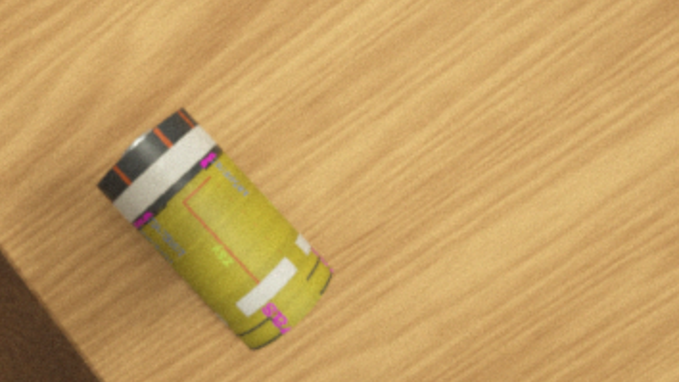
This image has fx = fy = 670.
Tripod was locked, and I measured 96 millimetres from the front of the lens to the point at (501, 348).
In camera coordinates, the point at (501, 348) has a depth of 96 millimetres.
